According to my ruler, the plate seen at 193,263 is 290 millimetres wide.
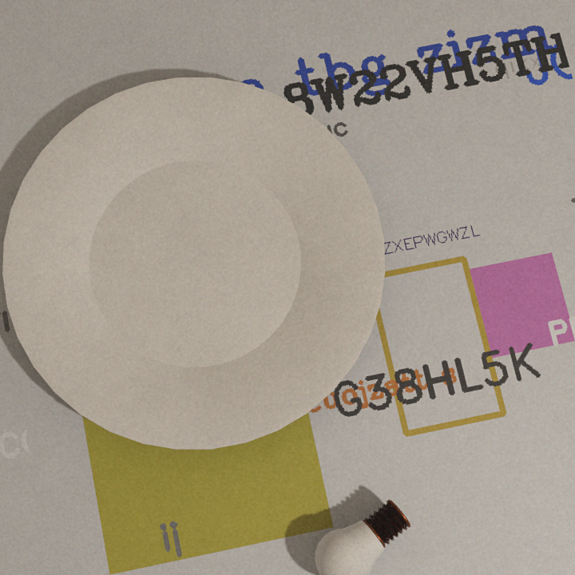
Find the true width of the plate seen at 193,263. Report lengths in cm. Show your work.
Real size: about 29.0 cm (your figure)
So the width is 29.0 cm.
